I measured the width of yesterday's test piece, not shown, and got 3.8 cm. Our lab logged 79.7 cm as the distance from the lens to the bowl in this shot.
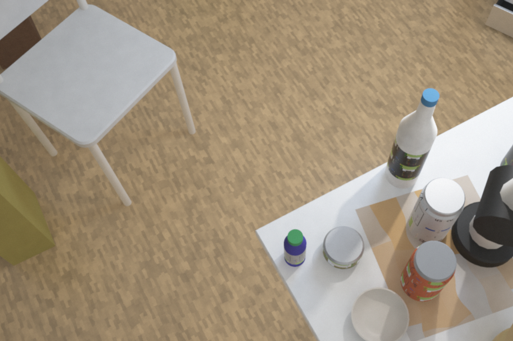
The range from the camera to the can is 82.2 cm.
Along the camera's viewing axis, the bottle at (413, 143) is 77.8 cm out.
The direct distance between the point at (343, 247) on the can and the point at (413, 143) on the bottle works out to 18.5 cm.
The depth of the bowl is 79.7 cm.
